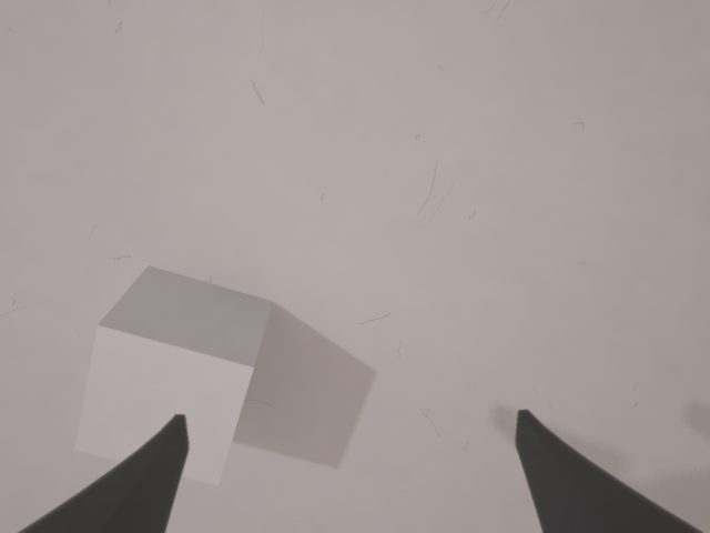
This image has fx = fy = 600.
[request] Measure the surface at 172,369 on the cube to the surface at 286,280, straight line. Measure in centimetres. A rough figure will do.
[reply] 7 cm
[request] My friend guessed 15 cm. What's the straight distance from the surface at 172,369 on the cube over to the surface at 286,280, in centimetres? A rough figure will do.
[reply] 7 cm
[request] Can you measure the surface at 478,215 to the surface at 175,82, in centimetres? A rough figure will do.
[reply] 14 cm
